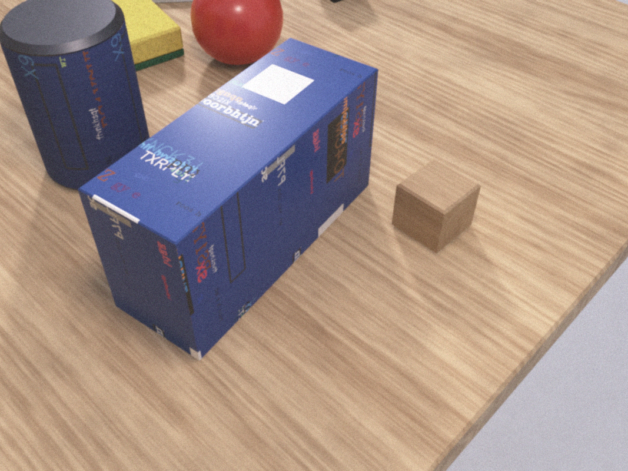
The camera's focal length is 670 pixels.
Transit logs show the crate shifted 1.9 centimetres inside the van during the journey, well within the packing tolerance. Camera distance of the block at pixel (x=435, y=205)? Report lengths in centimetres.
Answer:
39.1 cm.
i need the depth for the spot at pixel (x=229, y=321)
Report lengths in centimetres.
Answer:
36.6 cm.
